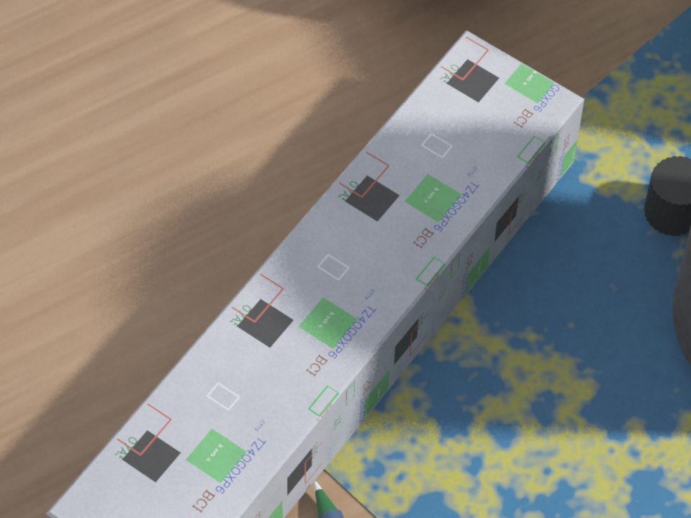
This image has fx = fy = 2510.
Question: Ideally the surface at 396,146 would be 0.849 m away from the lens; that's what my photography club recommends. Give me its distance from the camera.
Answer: It's about 0.737 m away.

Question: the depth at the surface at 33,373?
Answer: 0.737 m.

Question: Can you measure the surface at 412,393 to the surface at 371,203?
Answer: roughly 0.057 m

